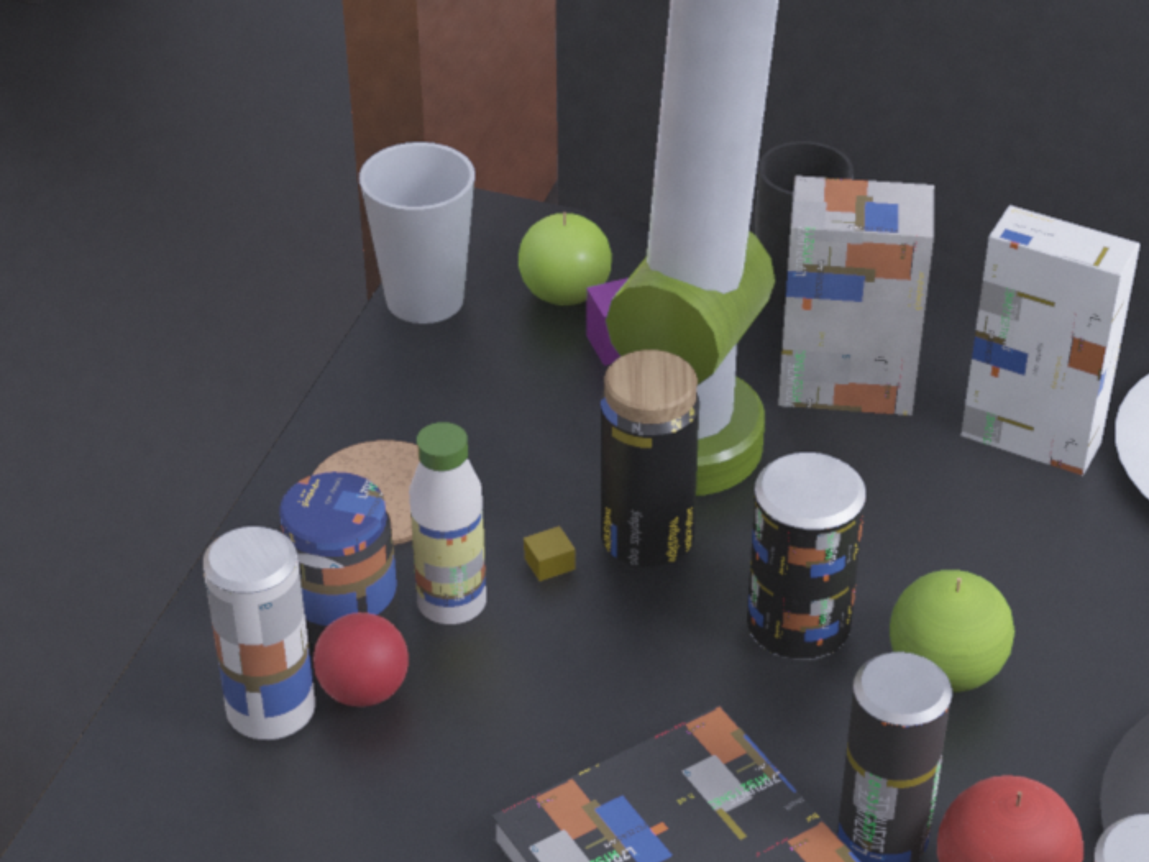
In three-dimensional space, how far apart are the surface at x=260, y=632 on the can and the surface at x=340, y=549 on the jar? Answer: 0.3 feet
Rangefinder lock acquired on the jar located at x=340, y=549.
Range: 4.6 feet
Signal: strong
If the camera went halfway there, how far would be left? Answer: 2.3 feet
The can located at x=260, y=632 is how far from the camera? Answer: 4.4 feet
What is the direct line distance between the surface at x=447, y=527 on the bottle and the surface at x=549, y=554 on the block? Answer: 0.3 feet
